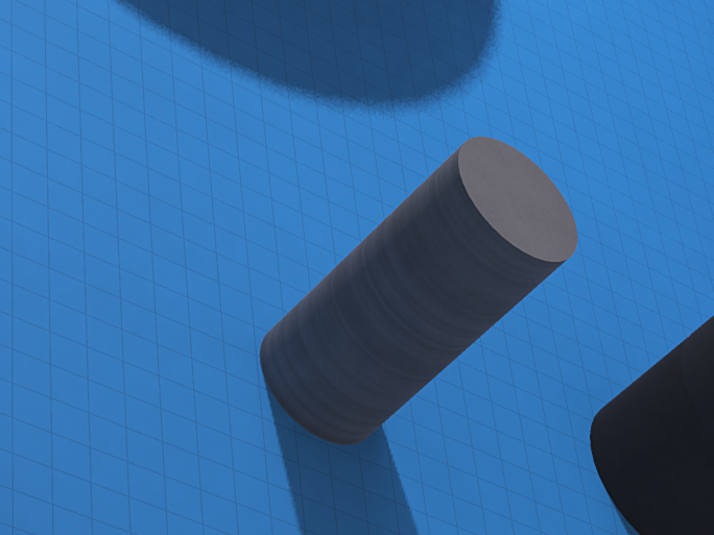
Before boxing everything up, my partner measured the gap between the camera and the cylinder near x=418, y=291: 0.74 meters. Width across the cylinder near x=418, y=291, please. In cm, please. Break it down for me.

Distance from the camera = 74.0 cm (from the question)
Edge pixels: (365, 238), (466, 347)
Size in the image = √((466 − 365)² + (347 − 238)²) = 149 px
Focal length ≈ 2390 px
Actual size = distance from the camera × size in the image / focal length = 74.0 × 149 / 2390 = 4.6 cm
